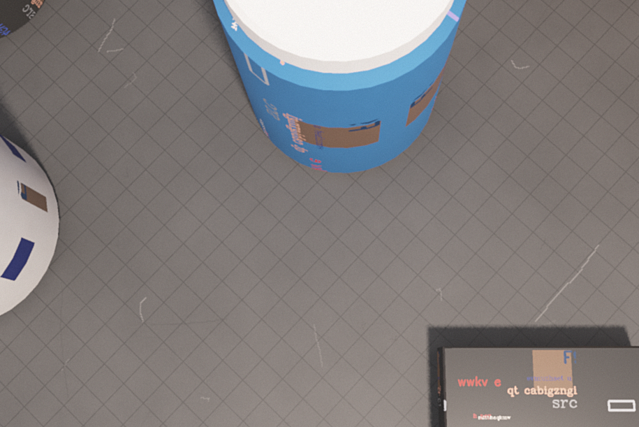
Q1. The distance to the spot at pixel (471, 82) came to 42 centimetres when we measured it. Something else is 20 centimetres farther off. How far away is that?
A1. That would be 62 centimetres.

